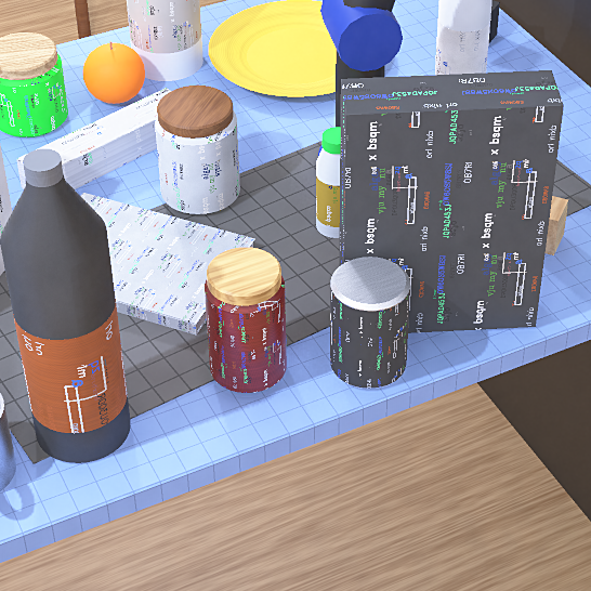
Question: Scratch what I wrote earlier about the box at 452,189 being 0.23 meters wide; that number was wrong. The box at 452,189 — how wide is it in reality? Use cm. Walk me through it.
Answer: Depth ~ 136.5 cm
Edge pixels: (340, 200), (550, 202)
Size in the image = sqrt((550 - 340)**2 + (202 - 200)**2) = 210 px
Focal length ~ 1480 px
Actual size = depth * size in the image / focal length = 136.5 * 210 / 1480 = 19.4 cm
